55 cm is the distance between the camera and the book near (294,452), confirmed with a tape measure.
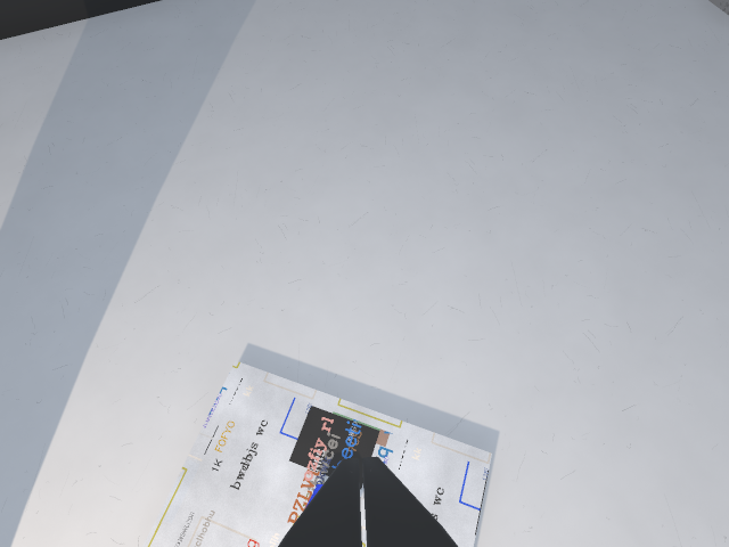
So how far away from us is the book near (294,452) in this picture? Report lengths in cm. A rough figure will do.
55 cm
